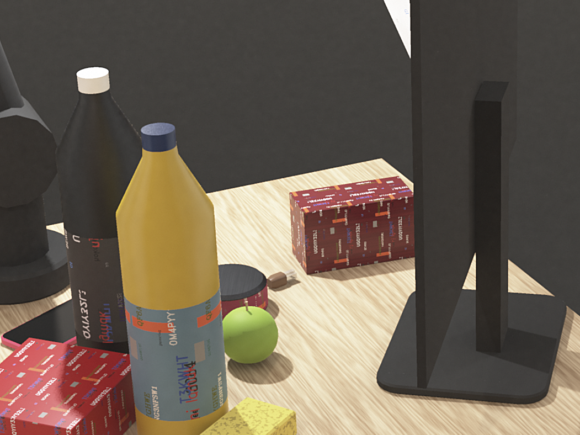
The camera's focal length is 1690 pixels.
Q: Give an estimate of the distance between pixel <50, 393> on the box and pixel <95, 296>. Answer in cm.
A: 14 centimeters.
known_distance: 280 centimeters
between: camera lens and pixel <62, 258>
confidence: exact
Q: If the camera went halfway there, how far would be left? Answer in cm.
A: 140 centimeters.
